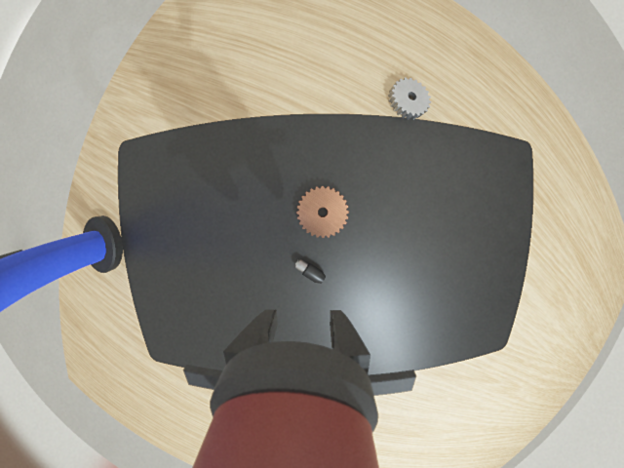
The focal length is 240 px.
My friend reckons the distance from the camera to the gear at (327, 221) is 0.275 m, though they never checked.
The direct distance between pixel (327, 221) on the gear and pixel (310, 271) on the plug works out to 0.06 m.
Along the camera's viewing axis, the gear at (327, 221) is 0.27 m out.
